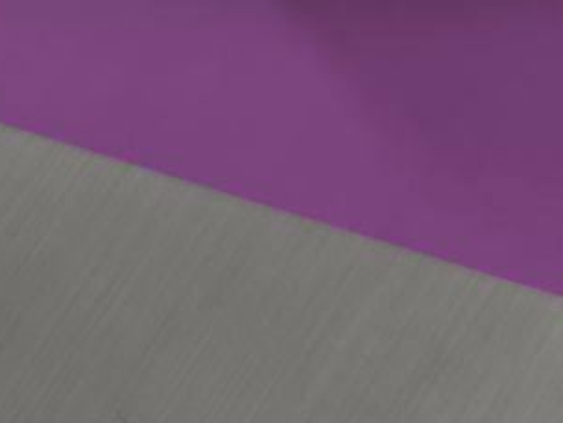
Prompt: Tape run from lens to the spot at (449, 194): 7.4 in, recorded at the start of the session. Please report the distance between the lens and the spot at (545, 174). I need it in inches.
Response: 7.3

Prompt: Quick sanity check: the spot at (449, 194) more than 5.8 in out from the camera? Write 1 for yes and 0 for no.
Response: 1

